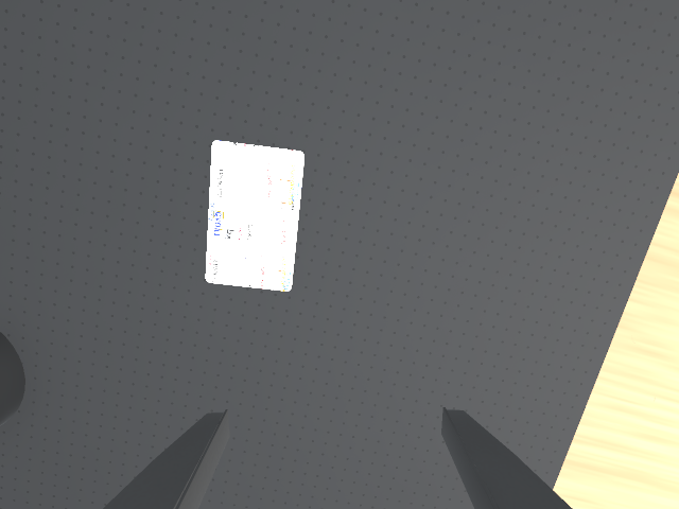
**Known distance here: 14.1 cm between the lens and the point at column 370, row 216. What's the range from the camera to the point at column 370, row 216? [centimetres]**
14.1 centimeters

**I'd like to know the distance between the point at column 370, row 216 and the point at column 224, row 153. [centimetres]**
6.9 centimeters

